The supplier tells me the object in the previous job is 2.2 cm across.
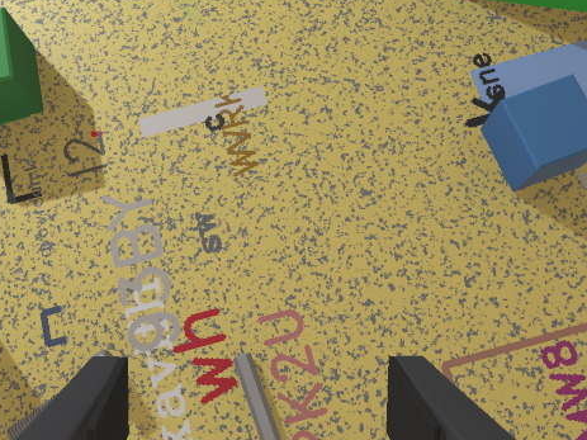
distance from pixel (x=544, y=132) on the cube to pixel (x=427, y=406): 13.7 cm
